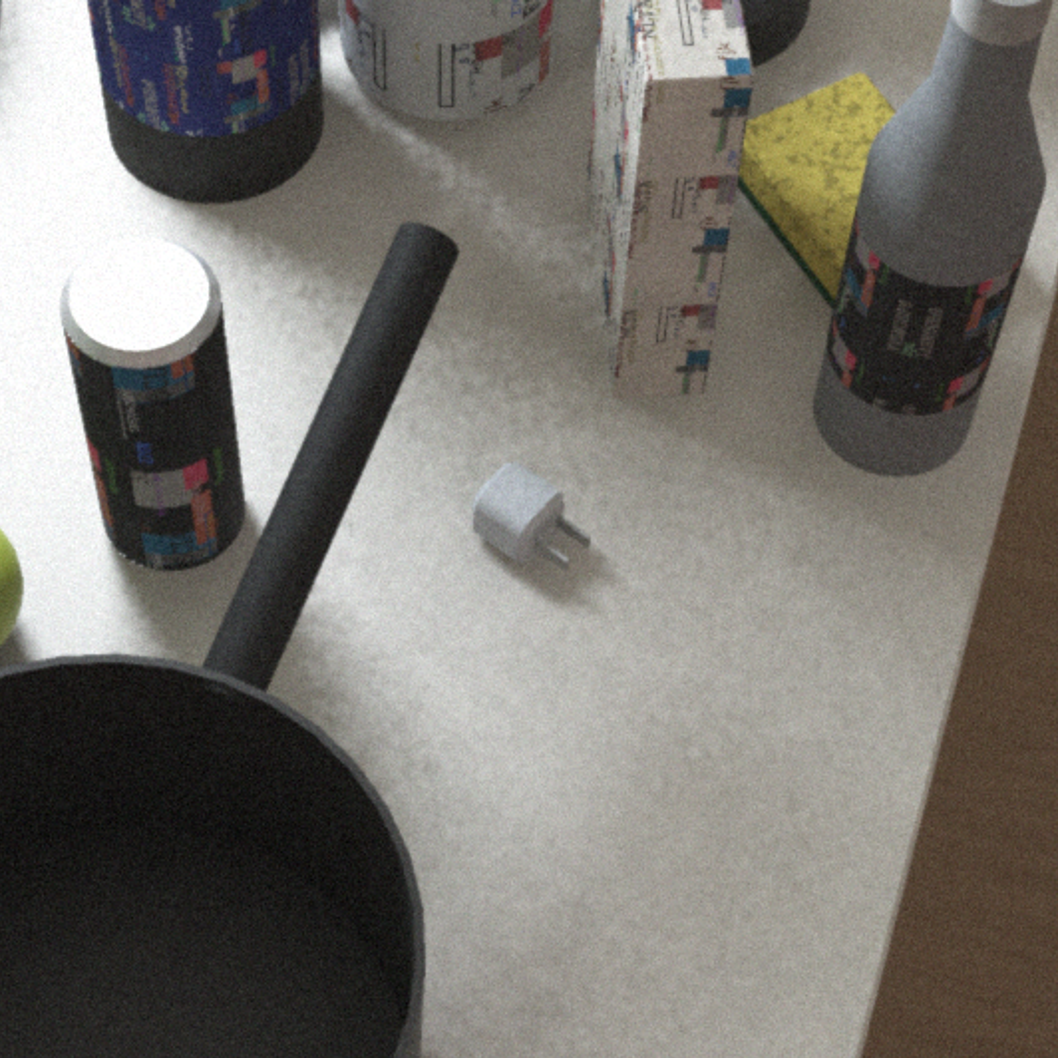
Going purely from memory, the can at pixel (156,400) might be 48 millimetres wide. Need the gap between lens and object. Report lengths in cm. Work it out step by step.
True size ≈ 5.1 cm
Endpoints: (83, 416), (232, 391)
Size in the image = √((232 − 83)² + (416 − 391)²) = 151 px
Focal length ≈ 2610 px
Depth = focal length × true size ÷ size in the image = 2610 × 5.1 ÷ 151 = 88.2 cm
